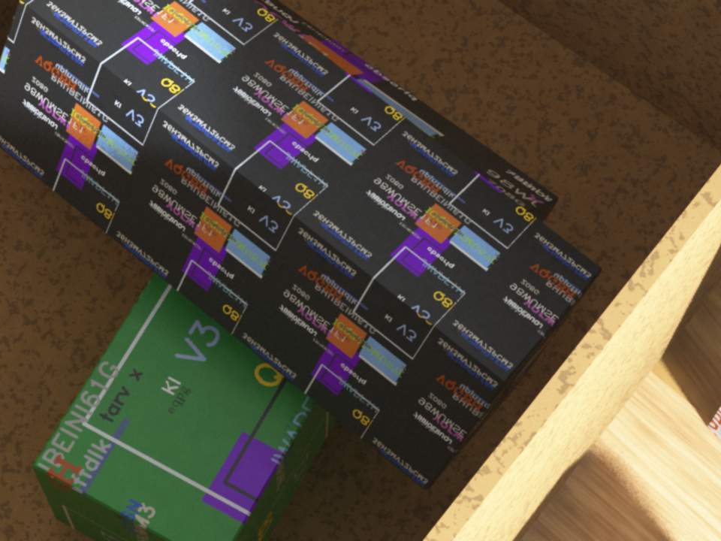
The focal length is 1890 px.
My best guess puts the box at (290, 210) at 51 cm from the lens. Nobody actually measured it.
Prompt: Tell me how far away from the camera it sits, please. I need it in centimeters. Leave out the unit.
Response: 61.2

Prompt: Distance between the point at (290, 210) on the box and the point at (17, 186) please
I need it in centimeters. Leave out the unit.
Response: 20.8

